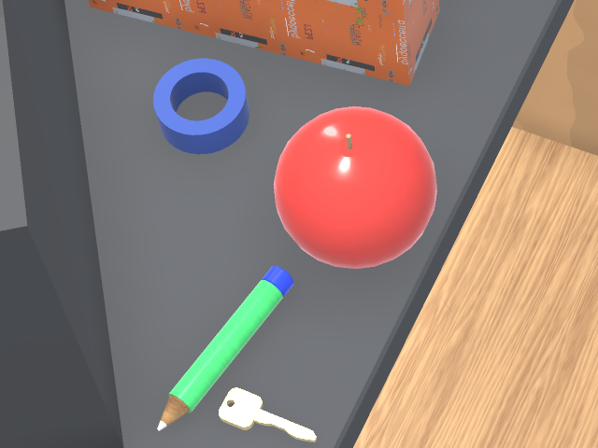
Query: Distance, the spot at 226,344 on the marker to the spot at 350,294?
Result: 7.2 cm
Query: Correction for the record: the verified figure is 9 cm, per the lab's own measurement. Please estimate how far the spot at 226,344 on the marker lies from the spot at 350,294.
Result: 9 cm
